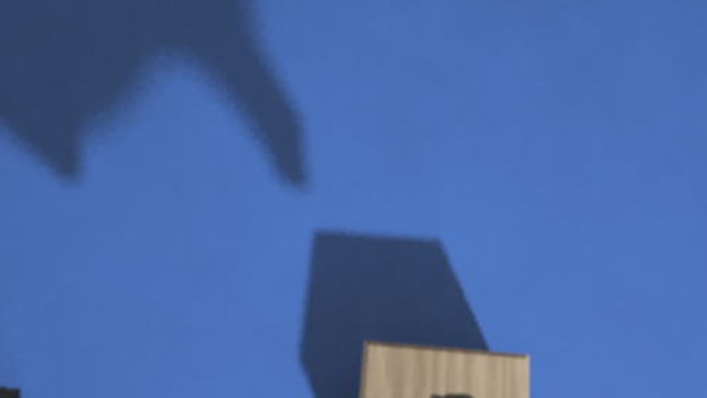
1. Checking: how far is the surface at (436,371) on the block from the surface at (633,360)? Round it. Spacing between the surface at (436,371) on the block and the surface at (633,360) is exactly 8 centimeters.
I get 8 centimeters.
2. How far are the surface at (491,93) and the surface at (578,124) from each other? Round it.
It comes to 3 centimeters.
